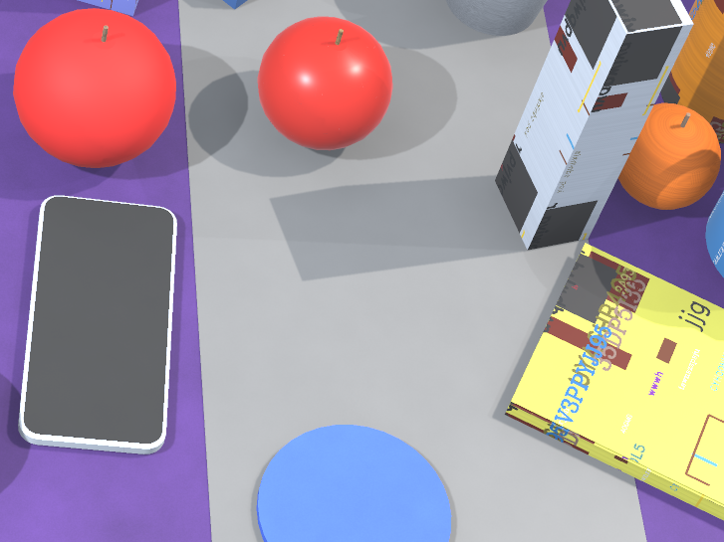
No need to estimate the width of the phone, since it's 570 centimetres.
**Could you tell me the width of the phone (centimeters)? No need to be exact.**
About 7 centimetres, going by the photo. Is 570 centimetres a typo?

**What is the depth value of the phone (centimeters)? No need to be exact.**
I'd say 107 centimetres.

